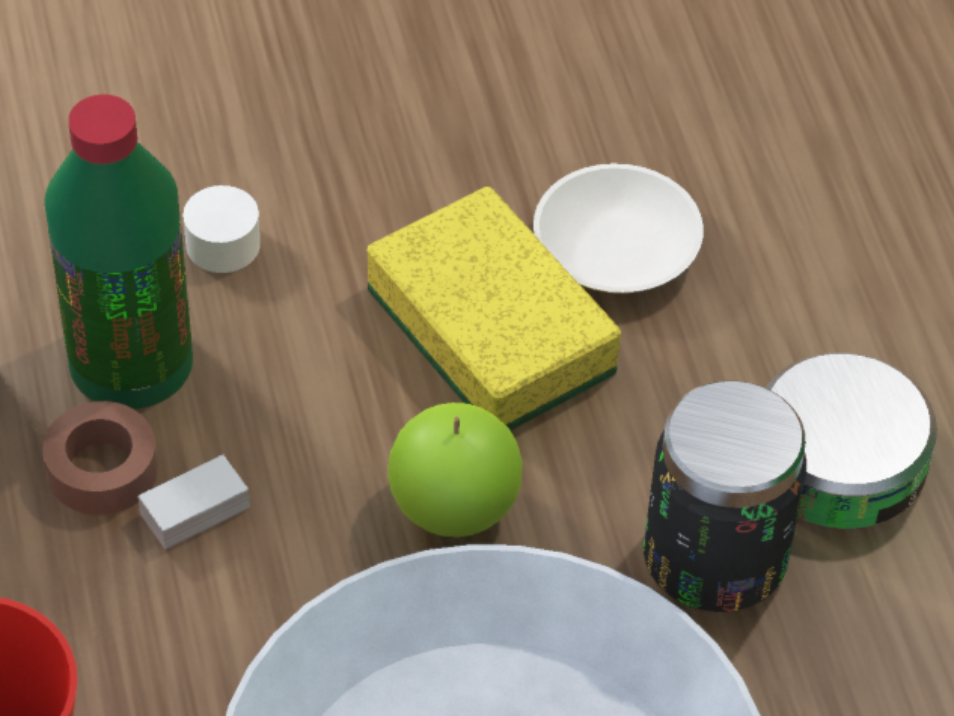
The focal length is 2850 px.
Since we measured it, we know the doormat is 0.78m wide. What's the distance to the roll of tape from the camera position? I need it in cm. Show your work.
Real size ≈ 5.3 cm
Opposite edges: (45, 467), (155, 449)
Apparent size = √((155 − 45)² + (467 − 449)²) = 111 px
Depth = focal length × real size / apparent size = 2850 × 5.3 / 111 = 136.1 cm
